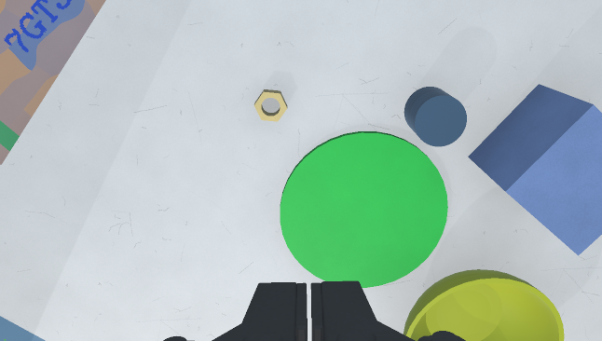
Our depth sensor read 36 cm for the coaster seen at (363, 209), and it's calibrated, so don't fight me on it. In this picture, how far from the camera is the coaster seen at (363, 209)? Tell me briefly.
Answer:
That's 36 cm.
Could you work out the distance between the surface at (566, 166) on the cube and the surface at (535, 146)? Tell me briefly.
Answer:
I get 2 cm.
